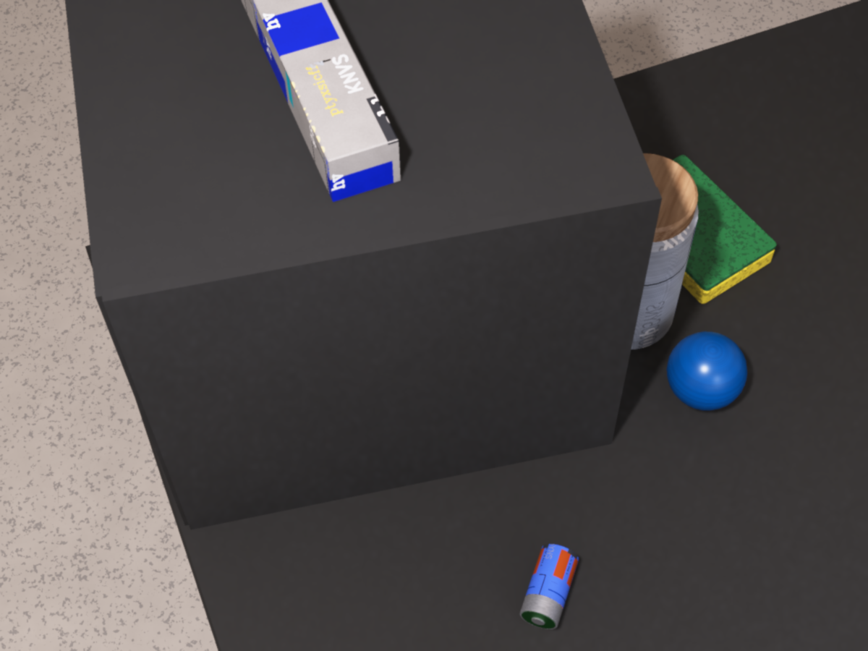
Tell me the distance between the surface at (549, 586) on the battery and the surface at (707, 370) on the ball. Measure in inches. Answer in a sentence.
Between the surface at (549, 586) on the battery and the surface at (707, 370) on the ball, the distance is 7.5 inches.
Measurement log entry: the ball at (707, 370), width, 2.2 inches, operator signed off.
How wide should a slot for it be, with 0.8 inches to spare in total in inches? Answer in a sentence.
It works out to 3 inches.
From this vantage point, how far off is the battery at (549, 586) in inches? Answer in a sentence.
The battery at (549, 586) has a depth from the camera of 35.7 inches.
